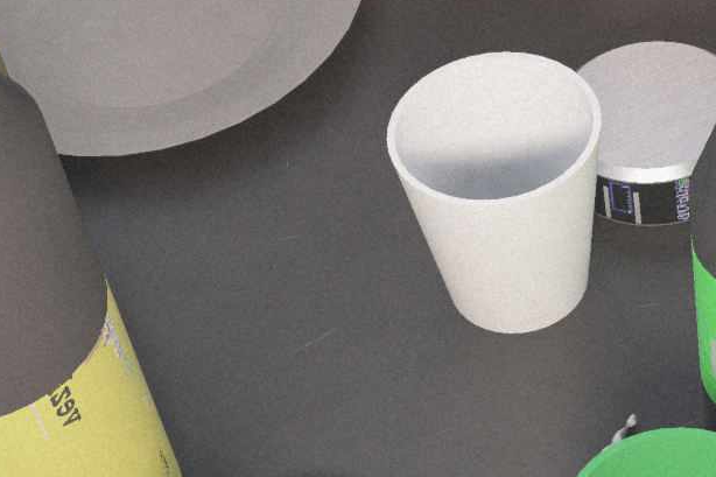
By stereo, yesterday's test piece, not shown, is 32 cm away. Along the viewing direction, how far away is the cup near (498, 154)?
around 87.9 cm
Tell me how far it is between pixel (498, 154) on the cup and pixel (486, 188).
around 1.8 cm
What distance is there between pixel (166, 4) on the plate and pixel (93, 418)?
around 37.8 cm
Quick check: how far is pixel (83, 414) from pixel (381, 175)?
around 27.7 cm
